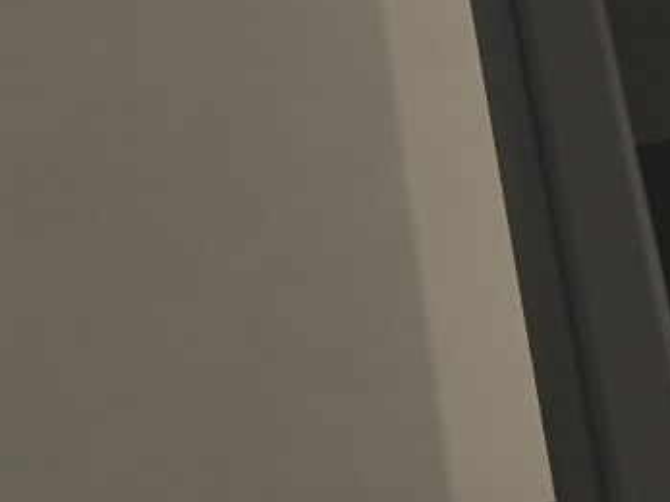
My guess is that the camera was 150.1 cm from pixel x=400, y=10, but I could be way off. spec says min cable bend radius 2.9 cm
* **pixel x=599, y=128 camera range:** 27.7 cm.
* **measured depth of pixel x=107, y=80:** 95.9 cm.
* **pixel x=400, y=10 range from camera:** 96.1 cm.
